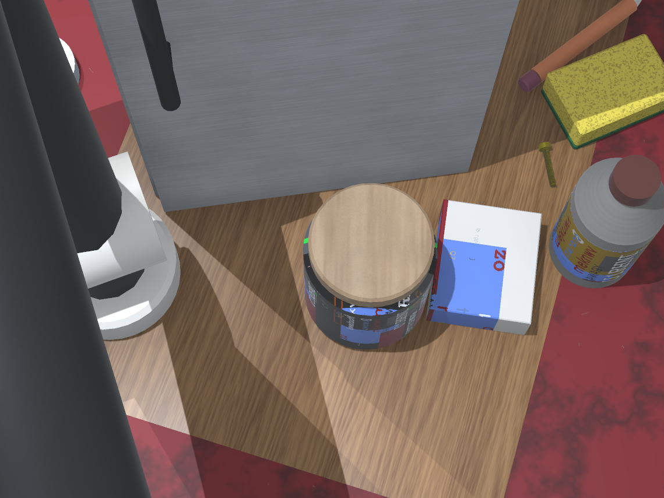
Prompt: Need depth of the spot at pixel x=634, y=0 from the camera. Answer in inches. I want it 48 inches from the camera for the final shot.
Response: 36.4 inches.

